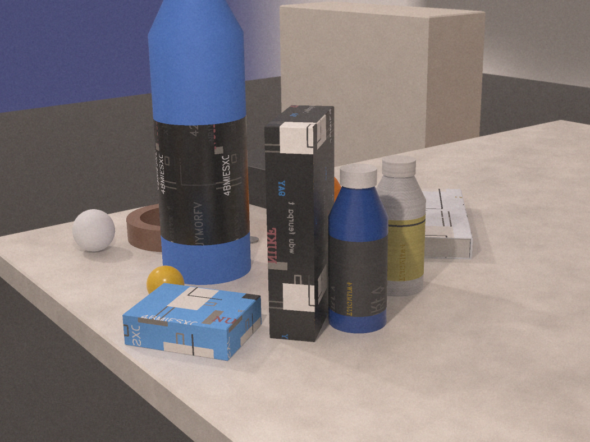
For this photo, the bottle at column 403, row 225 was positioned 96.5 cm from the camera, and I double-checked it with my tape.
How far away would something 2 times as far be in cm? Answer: That comes to 193 cm.
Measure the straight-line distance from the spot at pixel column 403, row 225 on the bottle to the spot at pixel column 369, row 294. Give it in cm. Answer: Taking depth into account, the spot at pixel column 403, row 225 on the bottle and the spot at pixel column 369, row 294 are 11.2 cm apart.
